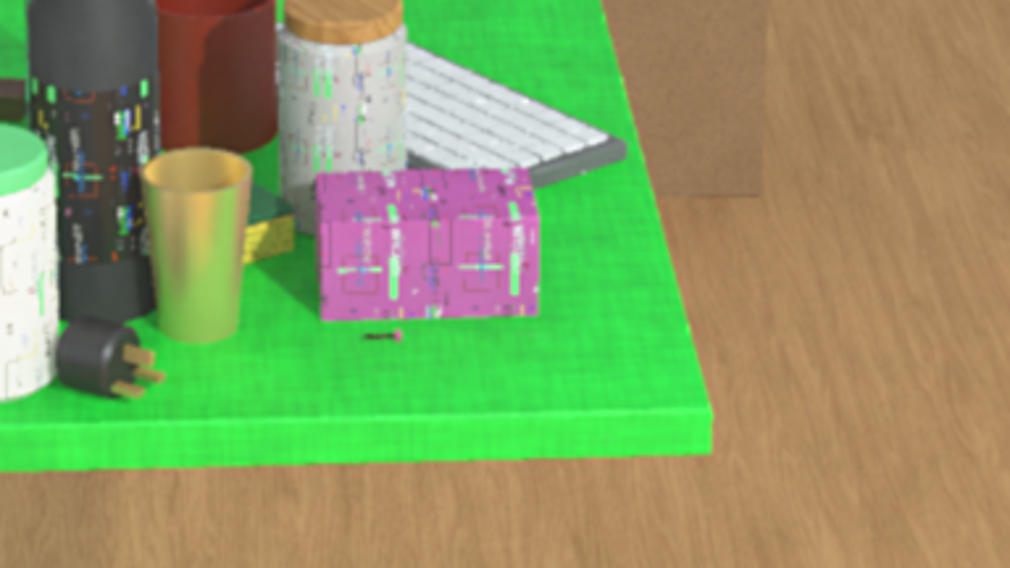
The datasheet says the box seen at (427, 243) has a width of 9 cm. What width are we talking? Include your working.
Physical size = 9.0 cm (as stated)
So the width is 9.0 cm.
